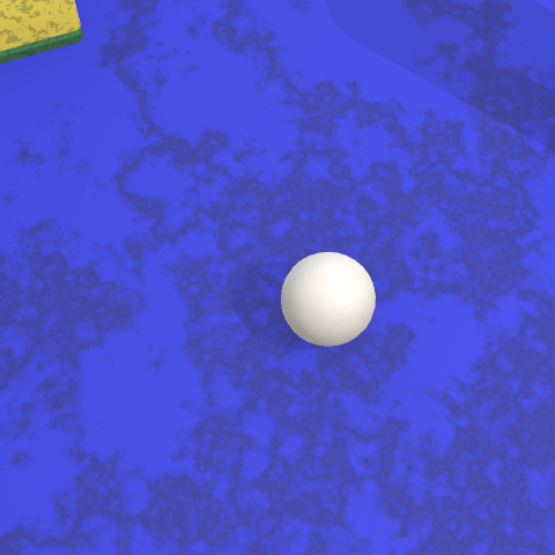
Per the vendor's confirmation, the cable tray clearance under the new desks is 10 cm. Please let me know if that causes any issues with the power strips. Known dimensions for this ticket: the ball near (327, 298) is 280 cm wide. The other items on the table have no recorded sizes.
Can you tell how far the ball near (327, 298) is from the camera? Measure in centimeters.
Approx. 30.7 cm.
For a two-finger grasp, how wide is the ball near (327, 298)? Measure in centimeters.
Roughly 3.1 cm. The 280 cm figure must have the wrong number or unit.
